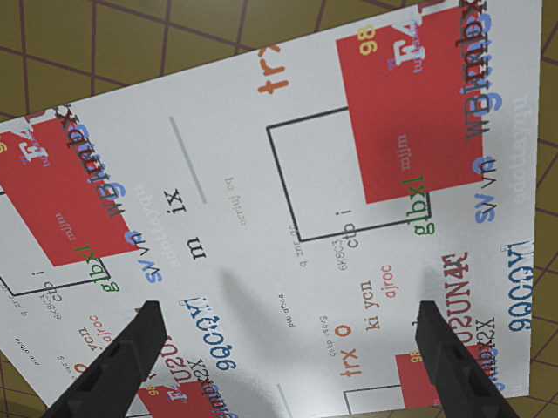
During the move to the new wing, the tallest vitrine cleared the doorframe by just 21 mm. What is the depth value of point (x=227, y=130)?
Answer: About 143 mm.
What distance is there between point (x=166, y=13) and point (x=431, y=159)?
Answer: About 115 mm.
